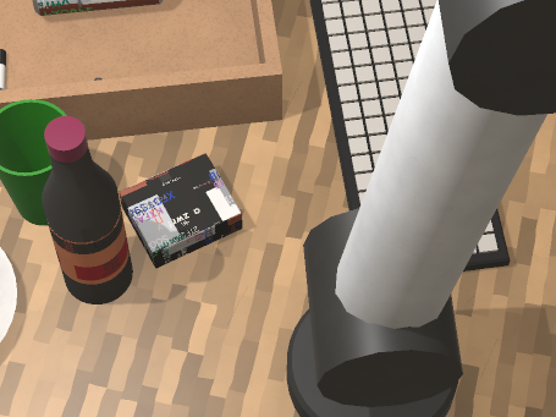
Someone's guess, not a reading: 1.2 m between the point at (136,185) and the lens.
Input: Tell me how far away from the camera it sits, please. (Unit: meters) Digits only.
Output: 1.287
